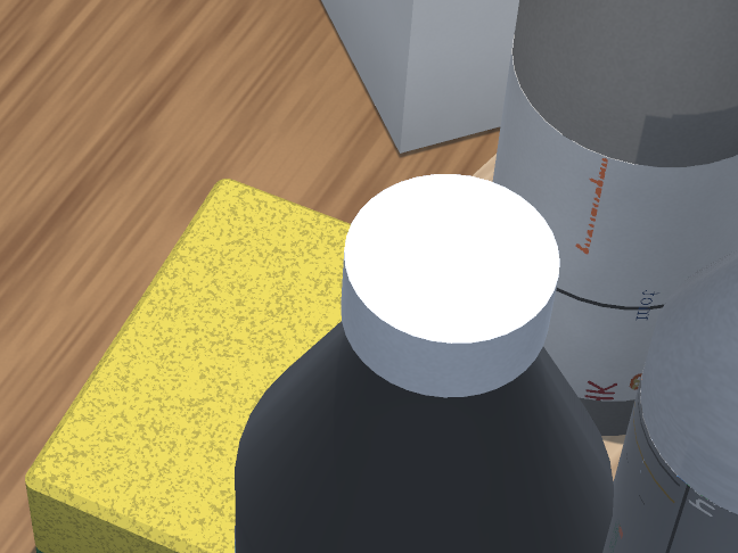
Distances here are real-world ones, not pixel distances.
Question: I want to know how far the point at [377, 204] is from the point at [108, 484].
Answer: 169mm

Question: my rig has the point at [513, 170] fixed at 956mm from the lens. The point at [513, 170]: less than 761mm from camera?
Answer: no

